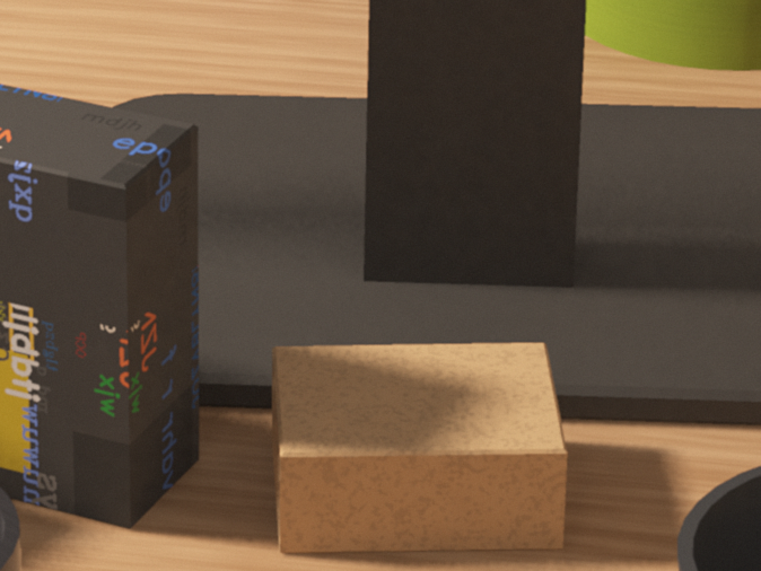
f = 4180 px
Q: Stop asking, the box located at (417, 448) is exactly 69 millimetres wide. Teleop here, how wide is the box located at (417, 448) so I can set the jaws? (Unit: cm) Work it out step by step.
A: True span = 6.9 cm, as given
Answer: 6.9 cm
